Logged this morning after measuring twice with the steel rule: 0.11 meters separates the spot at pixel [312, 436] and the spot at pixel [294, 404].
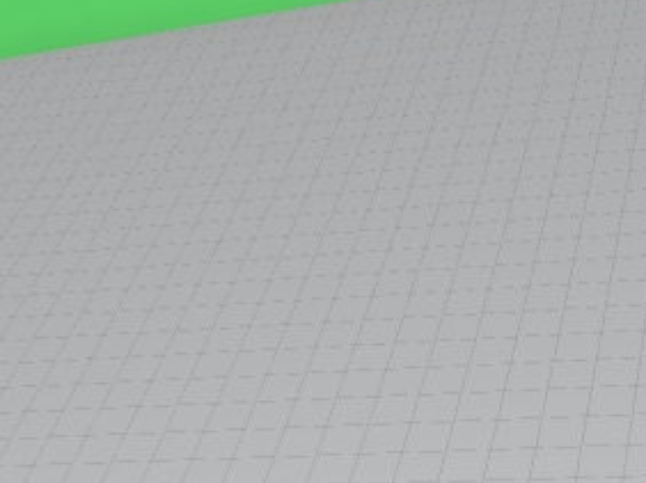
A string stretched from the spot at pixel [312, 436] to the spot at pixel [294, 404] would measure 0.11 meters.
